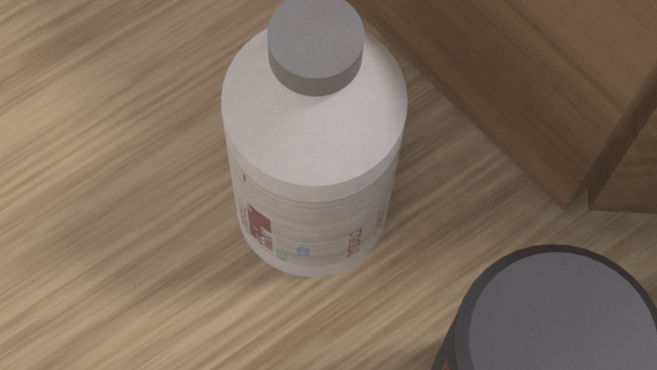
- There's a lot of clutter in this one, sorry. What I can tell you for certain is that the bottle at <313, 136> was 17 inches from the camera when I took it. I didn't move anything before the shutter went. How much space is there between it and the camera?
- I'll go with the given 17 inches.
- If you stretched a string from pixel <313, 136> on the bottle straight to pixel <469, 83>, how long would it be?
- It comes to 5.8 inches.
